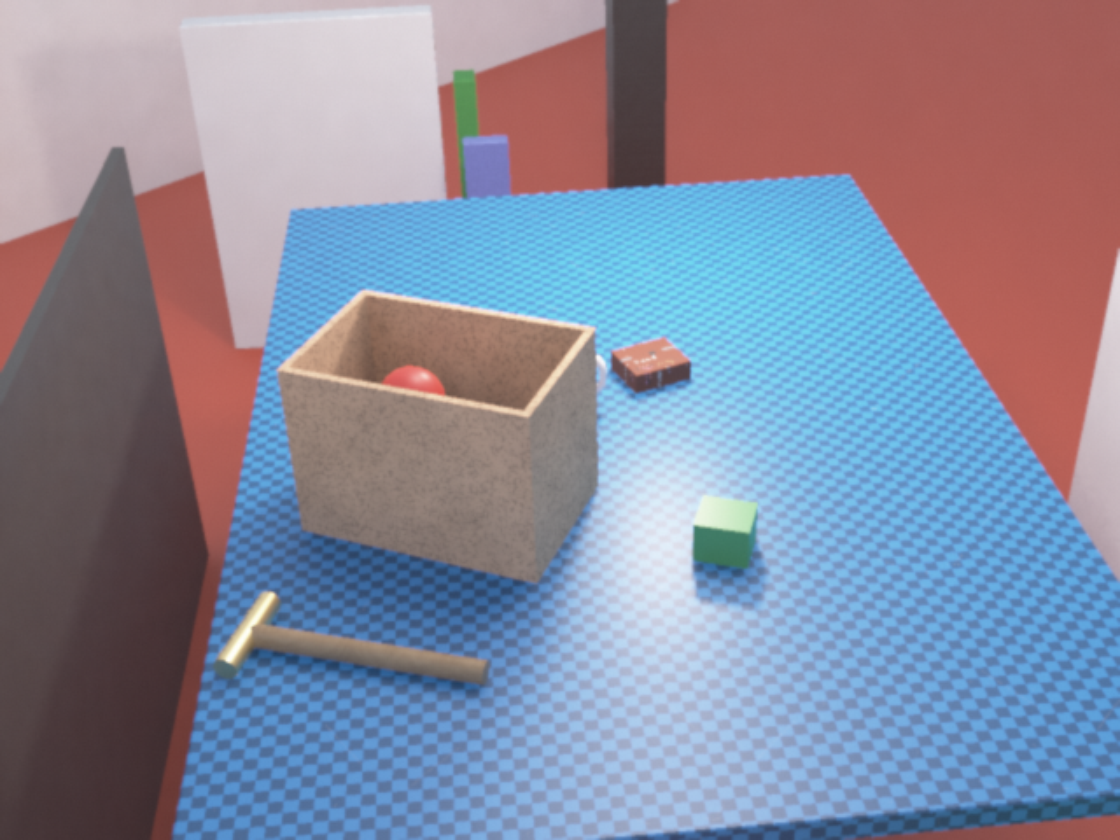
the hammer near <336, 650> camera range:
1.45 metres
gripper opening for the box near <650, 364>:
0.1 metres
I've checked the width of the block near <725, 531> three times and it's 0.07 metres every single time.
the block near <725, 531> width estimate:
0.07 metres
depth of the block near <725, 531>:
1.57 metres
